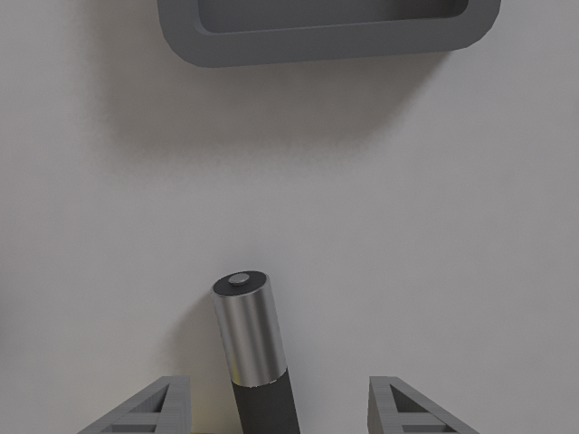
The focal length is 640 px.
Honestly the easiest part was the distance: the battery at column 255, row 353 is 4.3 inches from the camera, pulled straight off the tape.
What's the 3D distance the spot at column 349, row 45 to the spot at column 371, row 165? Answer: approximately 0.9 inches
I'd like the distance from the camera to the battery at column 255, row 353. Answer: 4.3 inches
